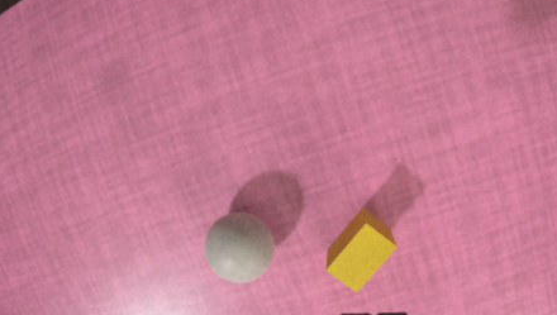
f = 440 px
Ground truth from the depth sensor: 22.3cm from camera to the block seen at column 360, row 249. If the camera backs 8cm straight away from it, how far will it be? 30.3cm
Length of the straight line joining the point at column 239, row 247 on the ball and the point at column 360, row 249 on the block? 6.3cm
